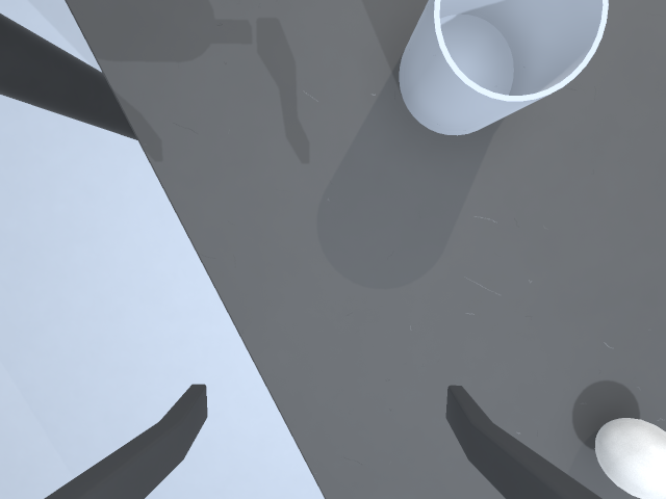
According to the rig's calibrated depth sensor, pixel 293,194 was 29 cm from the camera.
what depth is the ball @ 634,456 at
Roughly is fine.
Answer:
27 cm
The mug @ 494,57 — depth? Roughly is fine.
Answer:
27 cm
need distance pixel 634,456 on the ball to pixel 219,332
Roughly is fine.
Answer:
99 cm
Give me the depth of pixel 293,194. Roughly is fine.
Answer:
29 cm
